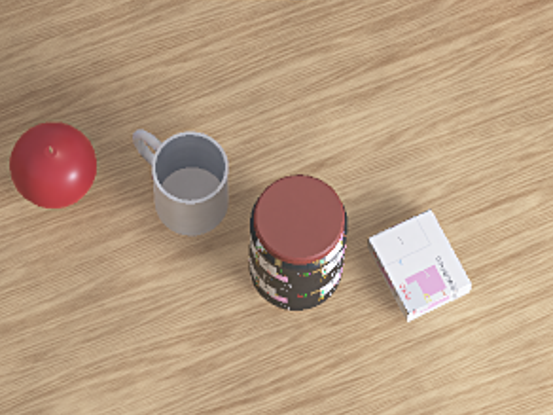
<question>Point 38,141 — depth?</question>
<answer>2.61 metres.</answer>
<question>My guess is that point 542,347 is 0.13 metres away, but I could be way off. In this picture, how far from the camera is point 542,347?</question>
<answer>2.63 metres.</answer>
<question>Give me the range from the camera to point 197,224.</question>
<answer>2.63 metres.</answer>
